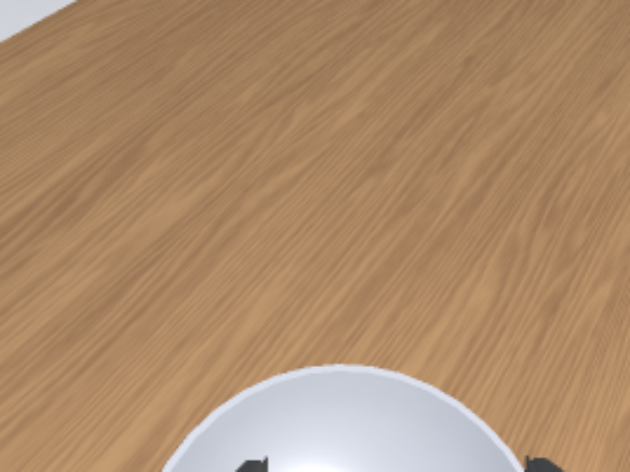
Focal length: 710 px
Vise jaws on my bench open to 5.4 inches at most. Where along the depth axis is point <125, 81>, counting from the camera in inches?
19 inches
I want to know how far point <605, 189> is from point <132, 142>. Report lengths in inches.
12 inches
